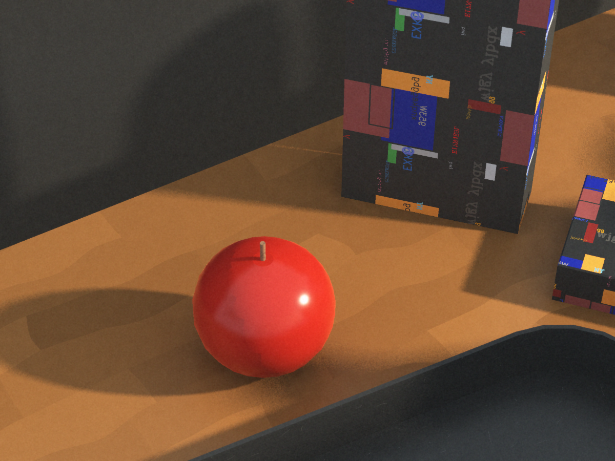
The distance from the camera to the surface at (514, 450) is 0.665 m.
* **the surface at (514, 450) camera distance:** 0.665 m.
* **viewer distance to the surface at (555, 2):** 0.702 m.
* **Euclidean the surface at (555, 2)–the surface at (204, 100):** 0.366 m.
